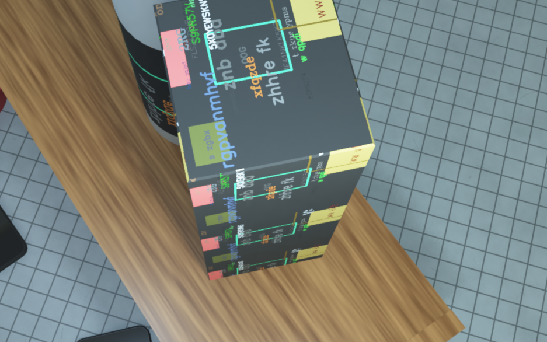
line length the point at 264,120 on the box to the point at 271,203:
53 mm
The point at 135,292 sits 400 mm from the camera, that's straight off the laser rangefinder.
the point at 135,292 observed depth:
400 mm
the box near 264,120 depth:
248 mm
